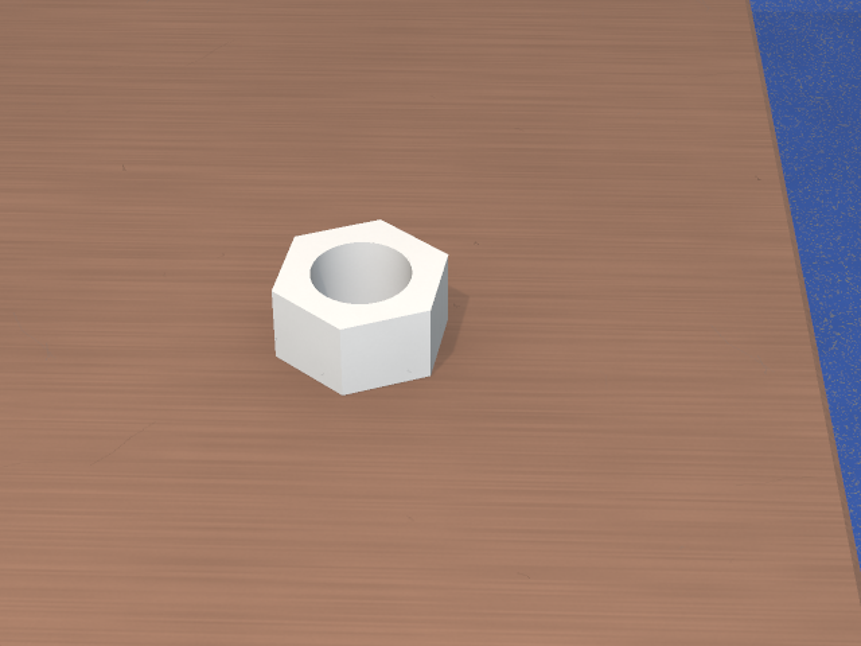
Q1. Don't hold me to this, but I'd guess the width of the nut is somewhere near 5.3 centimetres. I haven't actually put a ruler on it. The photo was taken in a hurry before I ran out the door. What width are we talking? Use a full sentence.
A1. The true width of the nut is 4.3 centimetres.

